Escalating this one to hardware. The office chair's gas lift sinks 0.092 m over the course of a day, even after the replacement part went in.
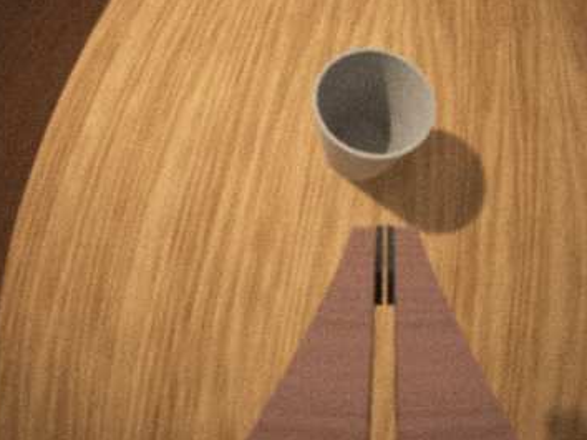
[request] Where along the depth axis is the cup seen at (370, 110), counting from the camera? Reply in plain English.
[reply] The distance between the lens and the cup seen at (370, 110) is 0.337 m.
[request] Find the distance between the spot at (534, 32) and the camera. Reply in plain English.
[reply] The camera sees the spot at (534, 32) at a depth of 0.377 m.
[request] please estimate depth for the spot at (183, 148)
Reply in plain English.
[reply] The spot at (183, 148) is at a depth of 0.356 m.
